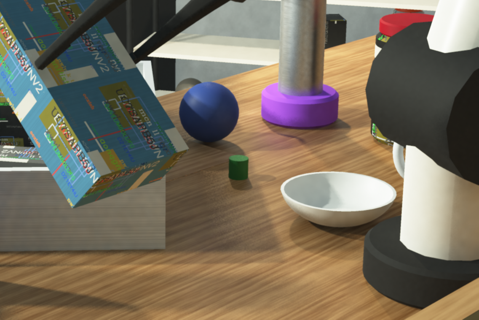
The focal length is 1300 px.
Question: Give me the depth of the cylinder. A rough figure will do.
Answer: approximately 133cm

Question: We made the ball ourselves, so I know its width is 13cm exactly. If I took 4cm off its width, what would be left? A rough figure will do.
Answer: 9cm

